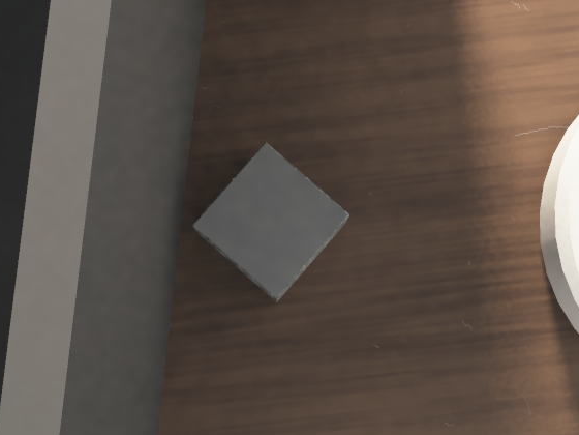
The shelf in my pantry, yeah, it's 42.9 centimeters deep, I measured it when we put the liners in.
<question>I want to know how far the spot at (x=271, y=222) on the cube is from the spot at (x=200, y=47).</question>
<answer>8.2 centimeters.</answer>
